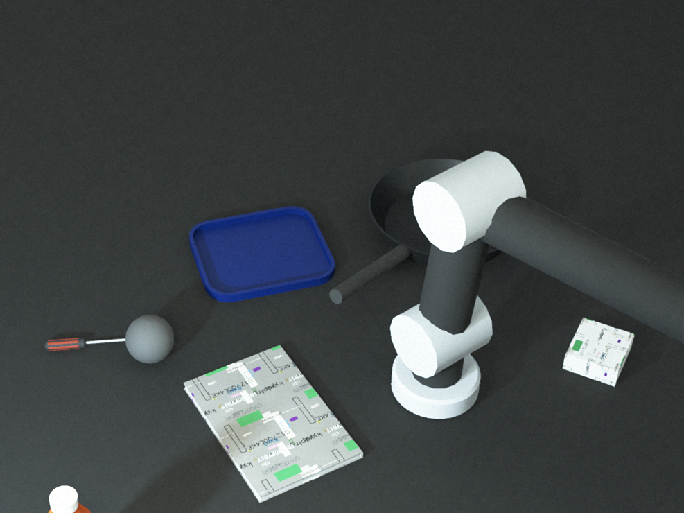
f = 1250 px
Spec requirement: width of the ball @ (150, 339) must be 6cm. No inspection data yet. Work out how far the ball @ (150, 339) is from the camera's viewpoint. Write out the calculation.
Real size ≈ 6.4 cm
Endpoints: (125, 339), (173, 339)
Apparent size = 173 - 125 = 48 px
Depth = focal length · real size / apparent size = 1250 · 6.4 / 48 = 166.7 cm
